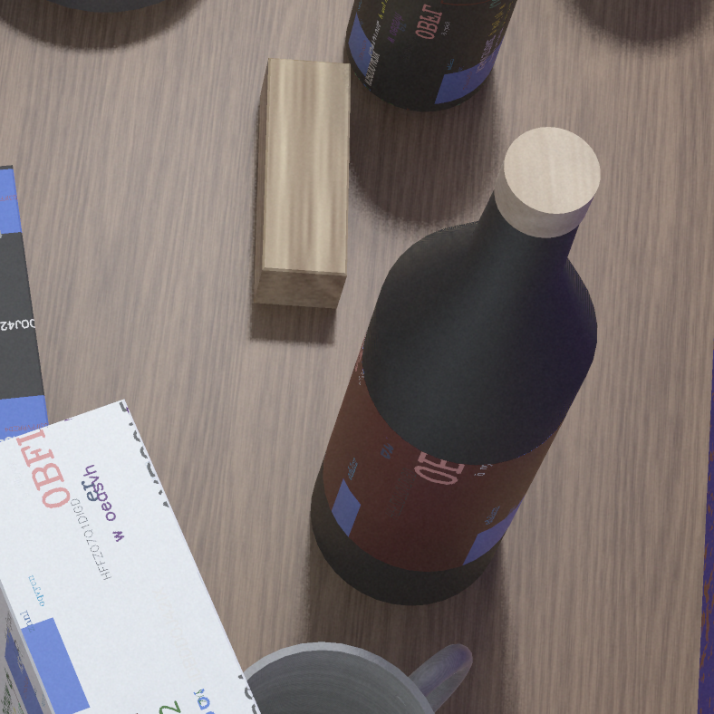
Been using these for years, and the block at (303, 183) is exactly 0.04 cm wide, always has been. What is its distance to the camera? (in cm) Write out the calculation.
0.04 cm can't be right, so I'll go by the picture.
True size: about 3.7 cm
Opposite edges: (257, 181), (348, 184)
Size in the image = sqrt((348 - 257)^2 + (184 - 181)^2) = 91 px
Focal length: about 3110 px
Distance from the camera = focal length * true size / size in the image = 3110 * 3.7 / 91 = 126.5 cm
